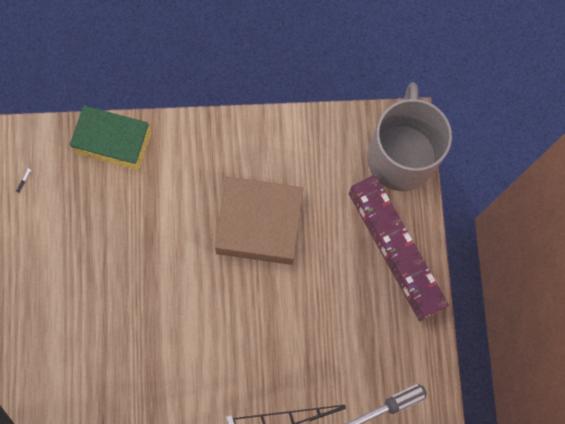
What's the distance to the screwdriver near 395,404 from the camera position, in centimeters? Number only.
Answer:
93.3
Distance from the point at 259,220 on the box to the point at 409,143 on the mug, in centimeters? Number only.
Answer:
23.2
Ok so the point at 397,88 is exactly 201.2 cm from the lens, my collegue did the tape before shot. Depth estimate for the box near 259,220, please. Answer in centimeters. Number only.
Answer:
106.3
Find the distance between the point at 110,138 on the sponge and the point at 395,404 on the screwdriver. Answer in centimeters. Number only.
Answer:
48.3
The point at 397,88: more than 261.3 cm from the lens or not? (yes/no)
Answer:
No
